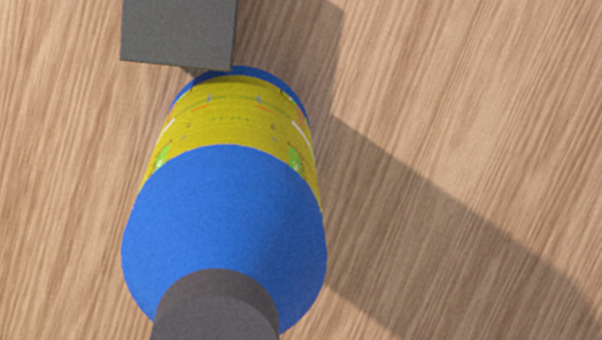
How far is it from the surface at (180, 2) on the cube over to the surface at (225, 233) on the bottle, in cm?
10.1
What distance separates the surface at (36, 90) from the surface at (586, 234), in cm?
22.9
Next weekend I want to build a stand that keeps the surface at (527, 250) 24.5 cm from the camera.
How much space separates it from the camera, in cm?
36.3
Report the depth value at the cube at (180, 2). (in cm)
28.3
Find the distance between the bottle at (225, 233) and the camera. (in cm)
21.5
